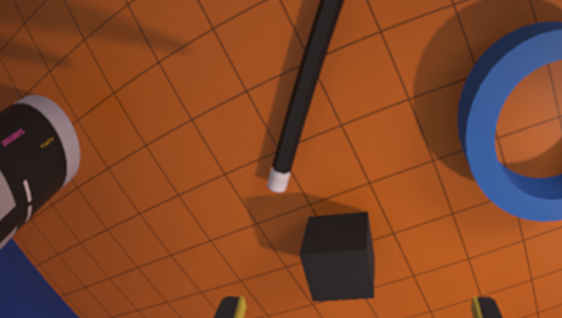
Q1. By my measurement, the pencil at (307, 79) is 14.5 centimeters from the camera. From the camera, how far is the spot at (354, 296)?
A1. 16.1 centimeters

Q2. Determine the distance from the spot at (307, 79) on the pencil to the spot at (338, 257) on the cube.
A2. 6.8 centimeters

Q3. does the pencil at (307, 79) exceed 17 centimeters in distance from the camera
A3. no

